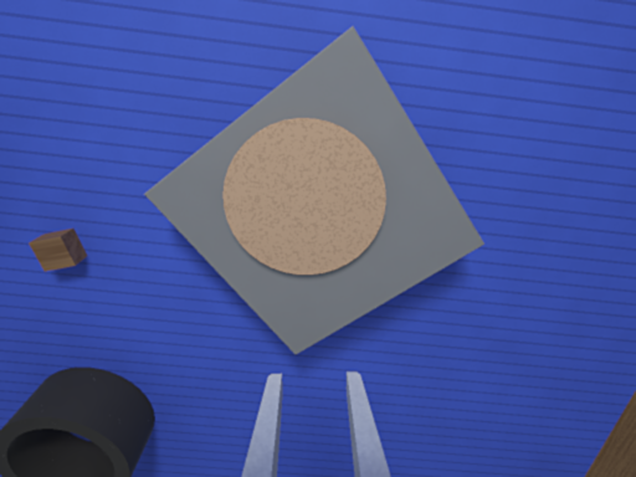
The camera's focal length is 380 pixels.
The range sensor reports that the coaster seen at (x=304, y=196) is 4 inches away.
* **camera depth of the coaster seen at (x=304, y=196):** 4 inches
